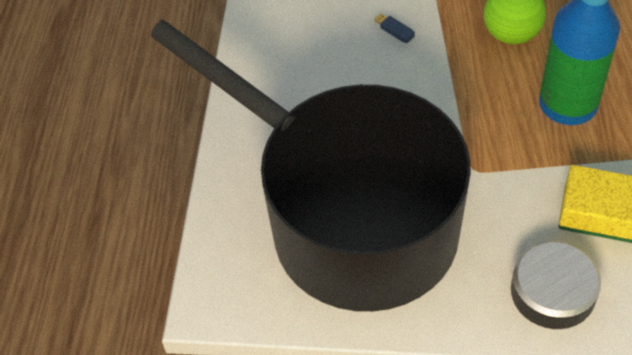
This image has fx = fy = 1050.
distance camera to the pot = 1.121 m
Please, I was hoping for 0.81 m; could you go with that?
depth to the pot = 1.121 m
